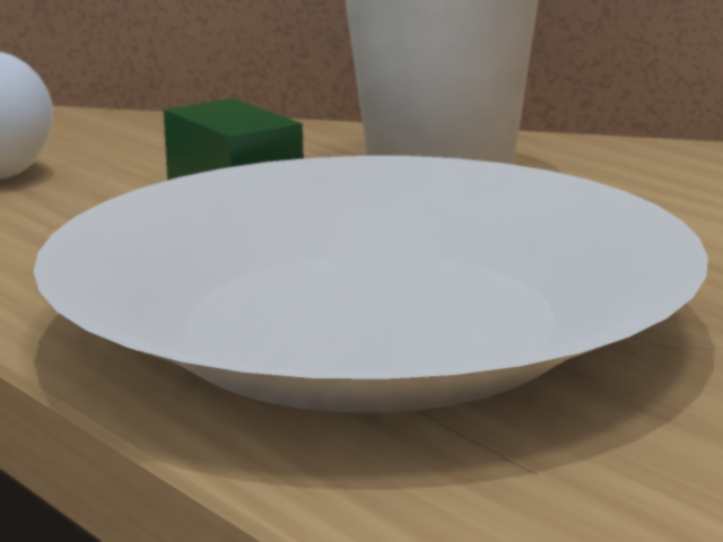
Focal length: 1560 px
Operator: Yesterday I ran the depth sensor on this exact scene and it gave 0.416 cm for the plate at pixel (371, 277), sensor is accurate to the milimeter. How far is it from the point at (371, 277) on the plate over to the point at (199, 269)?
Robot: 0.046 meters
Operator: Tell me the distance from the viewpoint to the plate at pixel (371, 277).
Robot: About 0.416 meters, going by the photo. Is 0.416 cm a typo?
